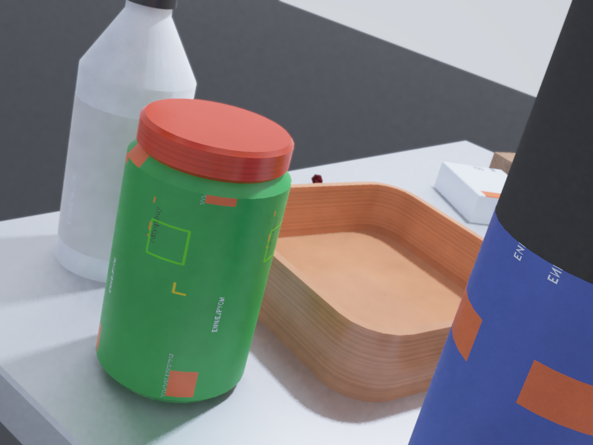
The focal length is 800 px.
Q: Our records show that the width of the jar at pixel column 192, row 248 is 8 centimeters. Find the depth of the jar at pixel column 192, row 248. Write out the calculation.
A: Real size ≈ 8.0 cm, as given
Edges: (113, 239), (270, 264)
Apparent size = √((270 - 113)² + (264 - 239)²) = 159 px
Depth = focal length · real size / apparent size = 800 · 8.0 / 159 = 40.3 cm
